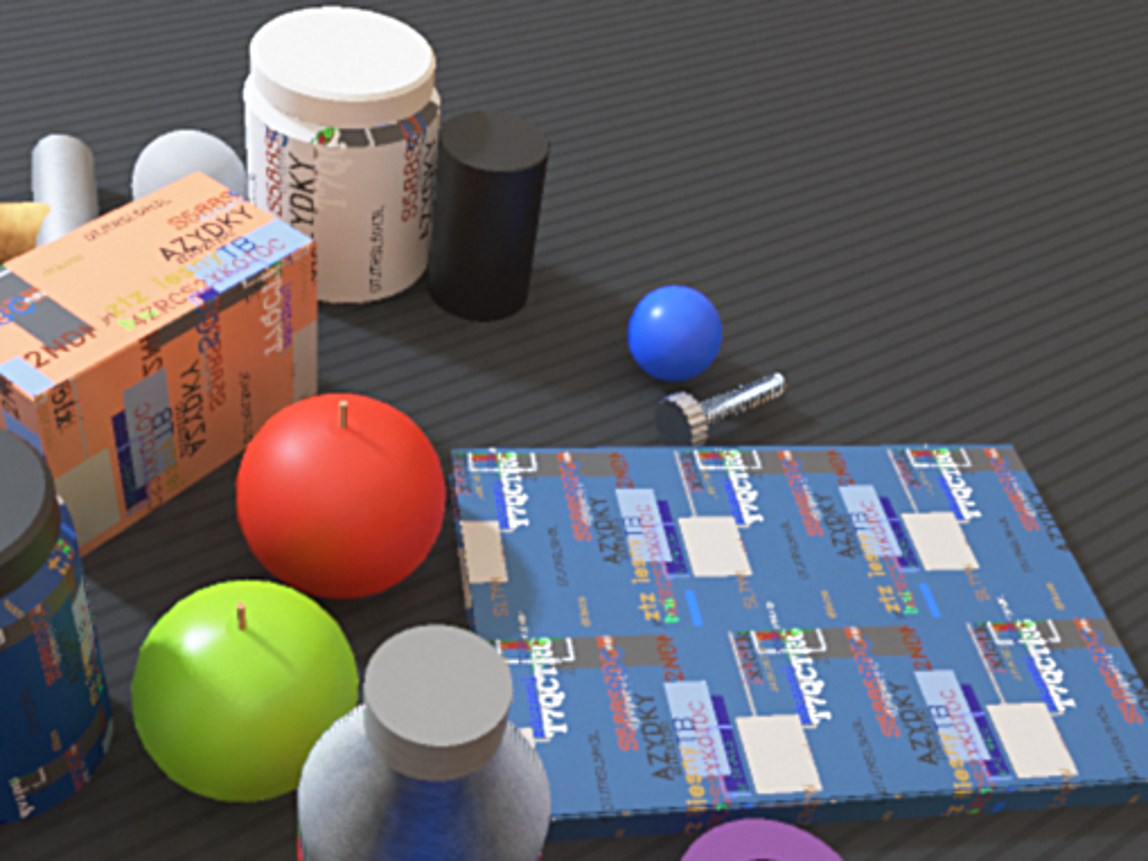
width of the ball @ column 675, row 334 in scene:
3.9 cm
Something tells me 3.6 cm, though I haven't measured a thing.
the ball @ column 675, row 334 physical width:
3.9 cm
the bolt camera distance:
51.2 cm
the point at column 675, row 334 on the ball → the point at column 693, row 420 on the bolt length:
4.1 cm
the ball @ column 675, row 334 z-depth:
52.9 cm
